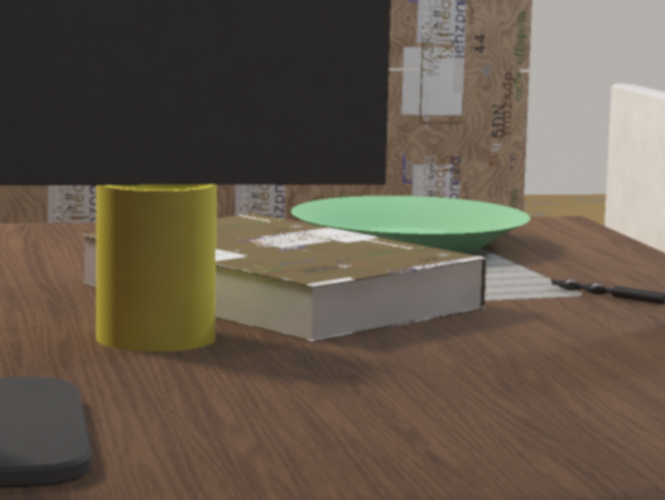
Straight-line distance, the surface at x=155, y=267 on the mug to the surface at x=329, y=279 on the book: 11.8 cm.
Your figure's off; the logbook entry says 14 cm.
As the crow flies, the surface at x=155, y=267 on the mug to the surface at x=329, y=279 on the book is 14 cm.
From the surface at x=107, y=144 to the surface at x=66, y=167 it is 2.7 cm.
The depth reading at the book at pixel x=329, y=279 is 135.7 cm.
